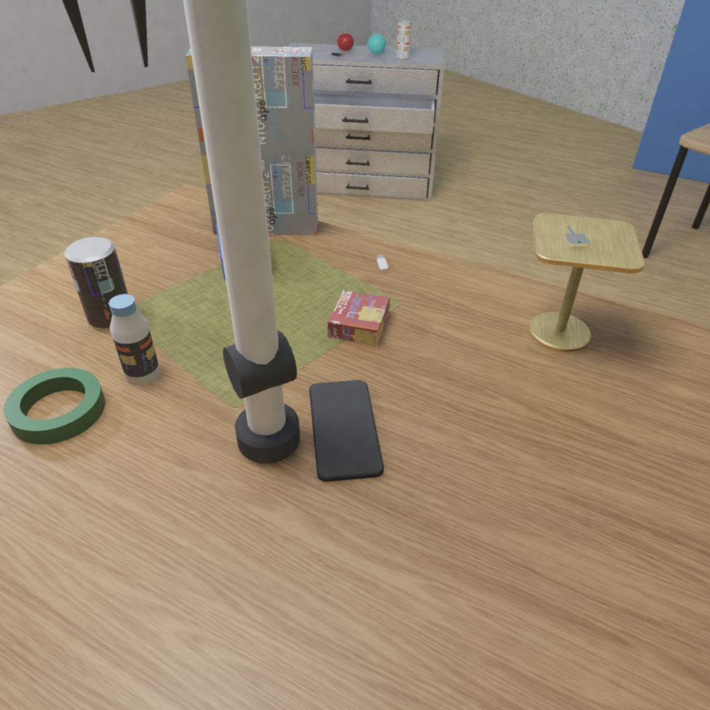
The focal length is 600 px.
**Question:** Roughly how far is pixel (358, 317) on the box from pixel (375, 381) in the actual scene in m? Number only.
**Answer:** 0.111

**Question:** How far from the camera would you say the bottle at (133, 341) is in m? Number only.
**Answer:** 0.754

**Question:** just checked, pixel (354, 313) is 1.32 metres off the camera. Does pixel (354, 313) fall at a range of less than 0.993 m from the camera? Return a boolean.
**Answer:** False

